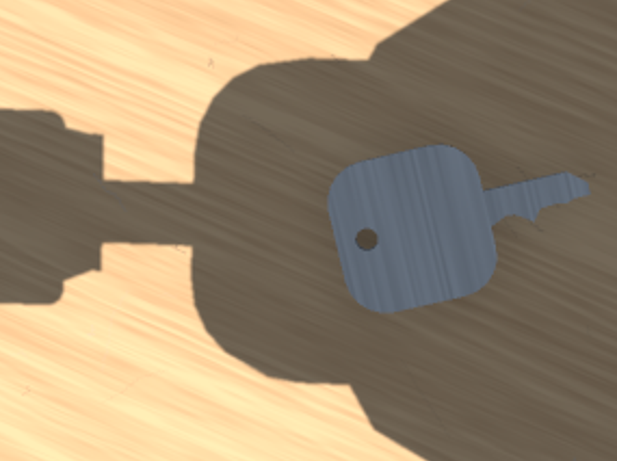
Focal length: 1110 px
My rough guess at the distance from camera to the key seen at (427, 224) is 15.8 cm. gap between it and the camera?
About 19.3 cm.
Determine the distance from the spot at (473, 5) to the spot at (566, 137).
About 2.8 cm.
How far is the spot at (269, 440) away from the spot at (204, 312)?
About 2.6 cm.
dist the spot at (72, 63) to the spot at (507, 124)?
About 7.9 cm.
